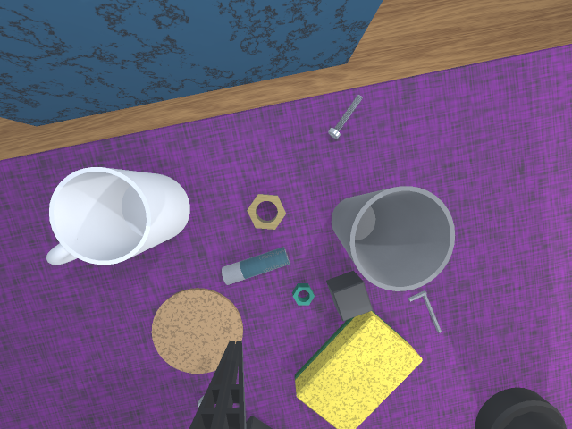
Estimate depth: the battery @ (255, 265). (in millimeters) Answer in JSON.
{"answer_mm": 229}

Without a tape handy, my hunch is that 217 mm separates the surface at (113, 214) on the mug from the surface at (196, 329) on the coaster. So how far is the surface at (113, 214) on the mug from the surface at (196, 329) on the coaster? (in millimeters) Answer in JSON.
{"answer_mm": 138}

